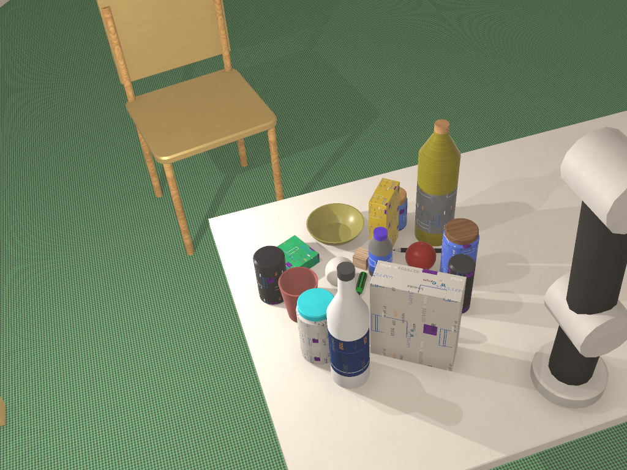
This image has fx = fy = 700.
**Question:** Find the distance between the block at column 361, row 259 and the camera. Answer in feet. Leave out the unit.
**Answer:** 5.1

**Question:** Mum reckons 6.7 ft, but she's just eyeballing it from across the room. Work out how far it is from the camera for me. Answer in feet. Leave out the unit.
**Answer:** 5.1

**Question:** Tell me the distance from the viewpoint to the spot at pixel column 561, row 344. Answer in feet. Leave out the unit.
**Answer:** 4.1

